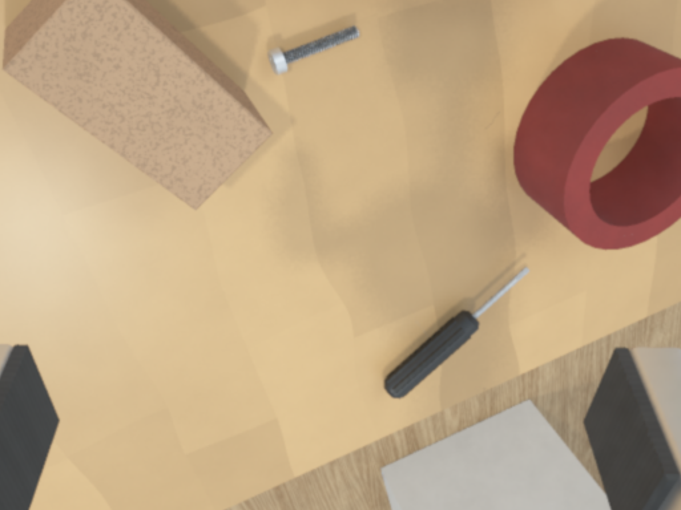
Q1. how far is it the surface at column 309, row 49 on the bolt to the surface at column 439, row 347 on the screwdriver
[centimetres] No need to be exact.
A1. 21 cm

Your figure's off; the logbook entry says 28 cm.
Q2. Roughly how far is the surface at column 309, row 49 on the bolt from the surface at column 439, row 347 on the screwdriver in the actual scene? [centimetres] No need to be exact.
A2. 28 cm

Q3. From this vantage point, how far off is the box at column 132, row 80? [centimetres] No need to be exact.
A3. 32 cm

